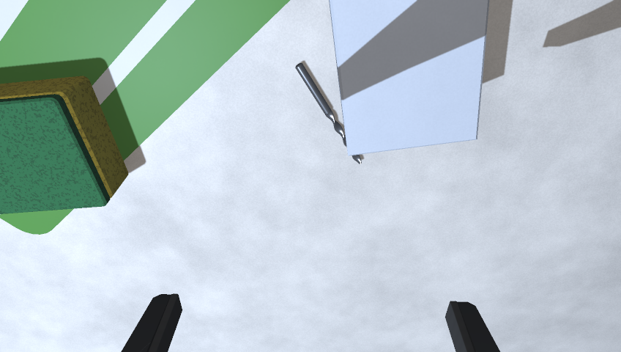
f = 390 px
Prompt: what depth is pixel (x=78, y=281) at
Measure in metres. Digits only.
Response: 0.284

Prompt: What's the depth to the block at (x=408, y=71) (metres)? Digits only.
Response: 0.148

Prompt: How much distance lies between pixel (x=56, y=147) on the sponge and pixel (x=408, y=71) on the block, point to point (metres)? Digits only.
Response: 0.164

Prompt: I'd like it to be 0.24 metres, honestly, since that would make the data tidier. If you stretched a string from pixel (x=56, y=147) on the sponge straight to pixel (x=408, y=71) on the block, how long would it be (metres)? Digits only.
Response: 0.164

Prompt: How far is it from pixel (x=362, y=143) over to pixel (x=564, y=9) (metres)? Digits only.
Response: 0.114

